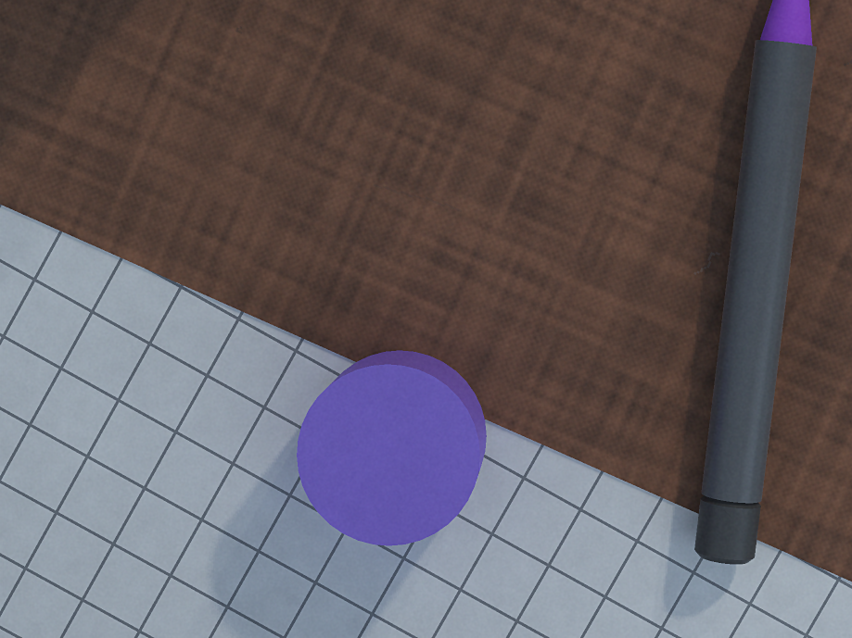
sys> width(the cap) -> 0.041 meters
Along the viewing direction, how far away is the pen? Depth: 0.427 meters.
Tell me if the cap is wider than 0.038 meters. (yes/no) yes
